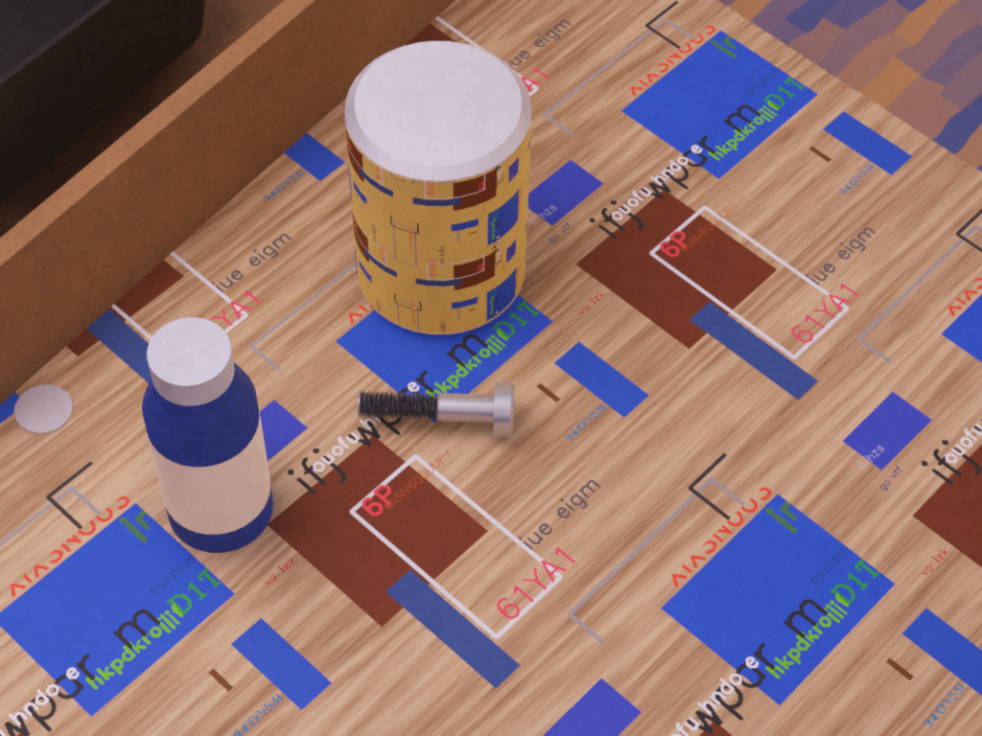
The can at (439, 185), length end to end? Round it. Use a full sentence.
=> The span of the can at (439, 185) along its longest direction is 13 cm.
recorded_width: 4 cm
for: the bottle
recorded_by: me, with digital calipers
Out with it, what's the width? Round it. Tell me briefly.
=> Measured across, the bottle comes to 4 cm.
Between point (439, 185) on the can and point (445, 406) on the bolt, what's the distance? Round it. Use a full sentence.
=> Taking depth into account, point (439, 185) on the can and point (445, 406) on the bolt are 9 cm apart.
